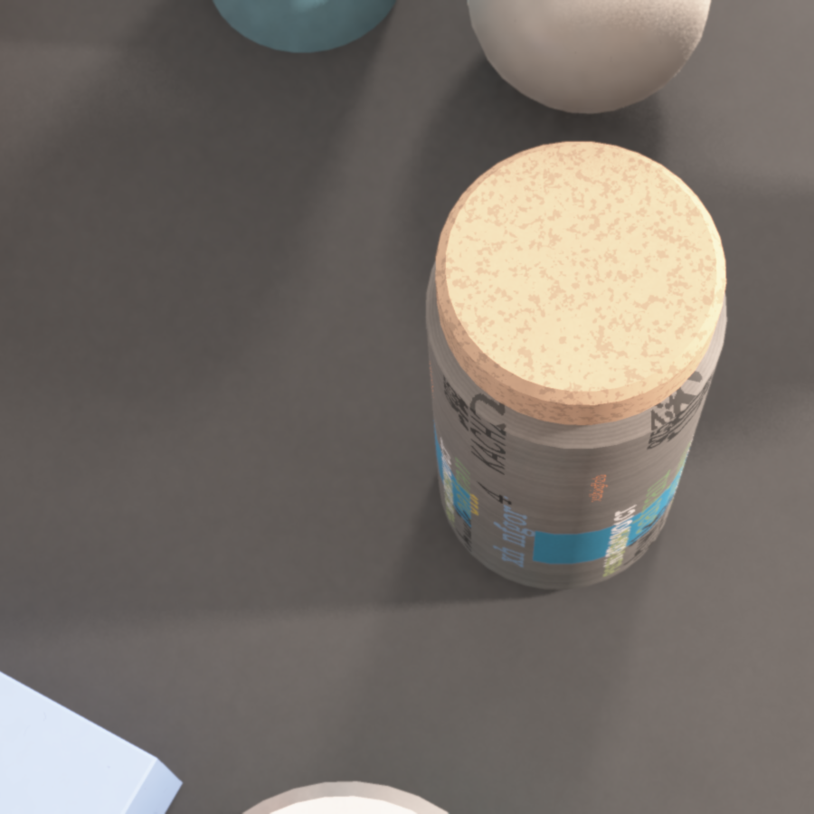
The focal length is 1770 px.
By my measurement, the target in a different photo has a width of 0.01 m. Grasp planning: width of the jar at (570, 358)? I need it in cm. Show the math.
Distance from the camera ≈ 36.0 cm
Endpoints: (430, 365), (715, 365)
Span in the image = 715 − 430 = 285 px
Physical span = distance from the camera × span in the image ÷ focal length = 36.0 × 285 ÷ 1770 = 5.8 cm
